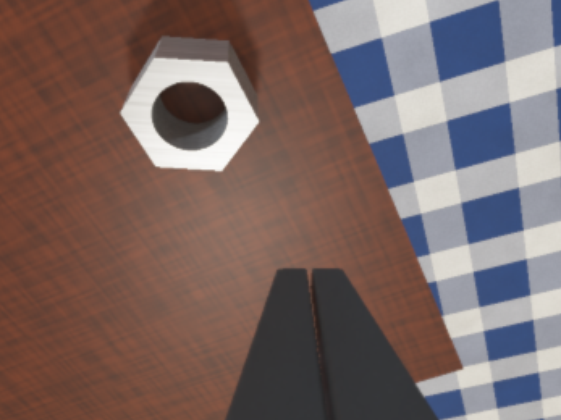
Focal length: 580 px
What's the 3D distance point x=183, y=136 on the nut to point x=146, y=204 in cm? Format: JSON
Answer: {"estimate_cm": 4.2}
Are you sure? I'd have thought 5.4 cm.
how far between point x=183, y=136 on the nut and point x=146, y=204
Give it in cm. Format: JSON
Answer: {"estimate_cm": 4.2}
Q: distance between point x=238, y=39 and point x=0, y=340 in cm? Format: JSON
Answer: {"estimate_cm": 18.3}
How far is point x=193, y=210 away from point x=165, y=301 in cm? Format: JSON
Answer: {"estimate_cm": 5.1}
